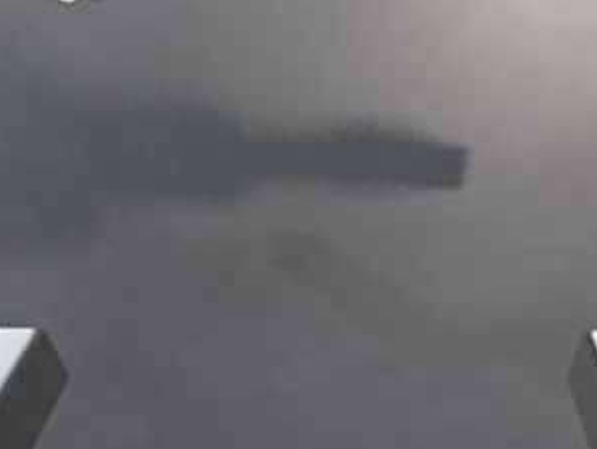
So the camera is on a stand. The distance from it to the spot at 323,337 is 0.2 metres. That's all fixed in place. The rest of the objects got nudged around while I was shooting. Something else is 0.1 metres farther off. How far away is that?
That would be 0.3 metres.
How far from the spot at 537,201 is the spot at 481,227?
0.018 metres
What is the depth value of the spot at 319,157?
The depth is 0.152 metres.
